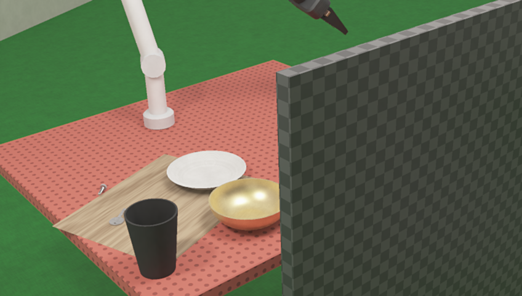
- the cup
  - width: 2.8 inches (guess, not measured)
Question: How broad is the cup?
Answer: 3 inches.

